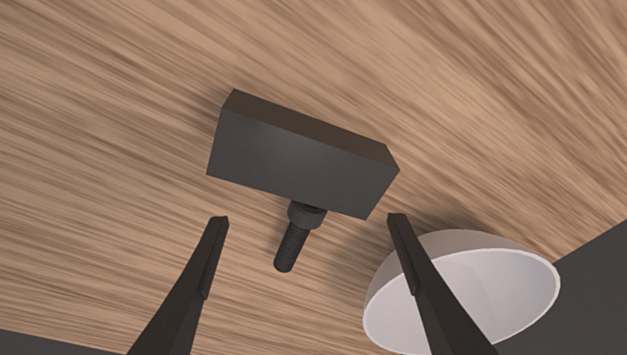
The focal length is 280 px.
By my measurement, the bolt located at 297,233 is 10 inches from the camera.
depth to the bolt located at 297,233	10 inches
